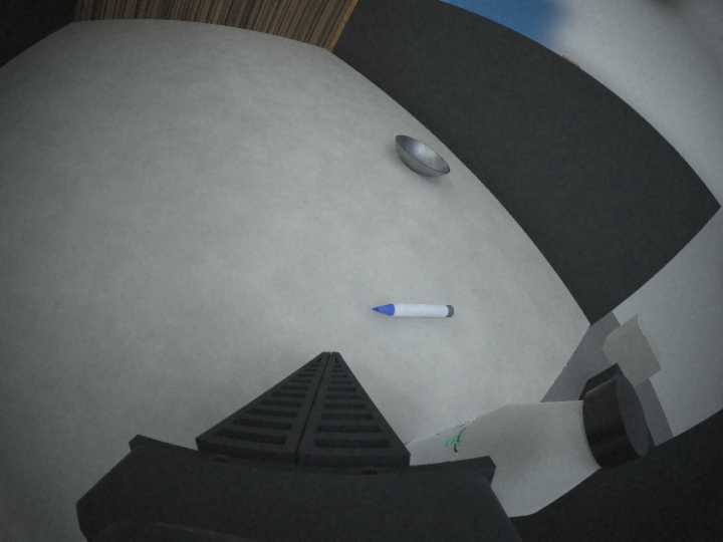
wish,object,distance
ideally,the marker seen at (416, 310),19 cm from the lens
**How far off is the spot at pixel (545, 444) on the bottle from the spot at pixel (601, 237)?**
63 cm.

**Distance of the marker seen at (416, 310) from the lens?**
26.2 cm.

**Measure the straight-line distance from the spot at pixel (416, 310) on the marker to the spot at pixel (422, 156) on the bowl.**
38.6 cm.

